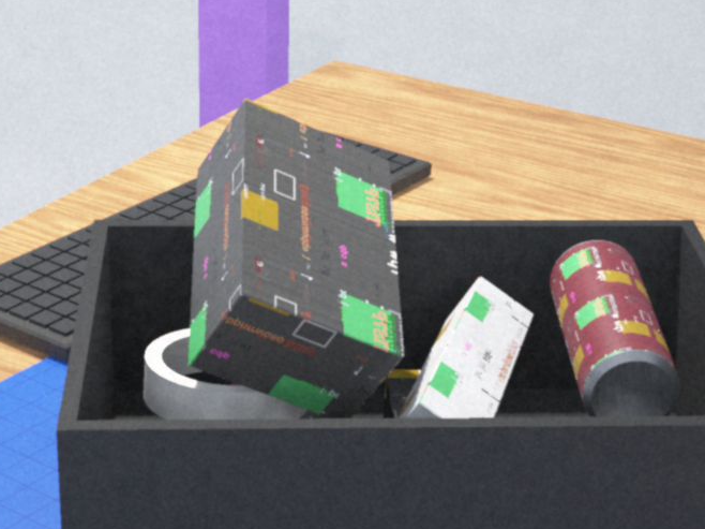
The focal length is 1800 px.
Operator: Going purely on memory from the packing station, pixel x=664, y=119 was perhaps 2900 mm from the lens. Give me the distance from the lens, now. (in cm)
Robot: roughly 373.4 cm
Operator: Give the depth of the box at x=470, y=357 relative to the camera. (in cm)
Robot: roughly 101.4 cm
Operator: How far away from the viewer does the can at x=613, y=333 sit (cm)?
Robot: roughly 97.6 cm
